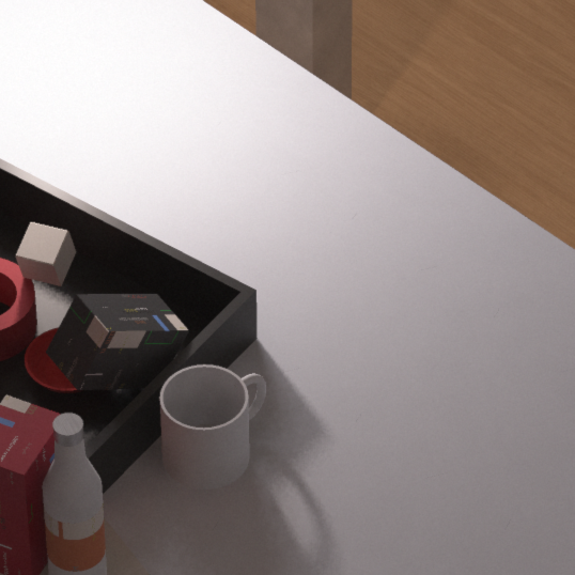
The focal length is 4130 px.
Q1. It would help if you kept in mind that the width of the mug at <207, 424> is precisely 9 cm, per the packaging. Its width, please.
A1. 9 cm

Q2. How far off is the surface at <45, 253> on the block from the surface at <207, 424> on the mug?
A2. Around 24 cm

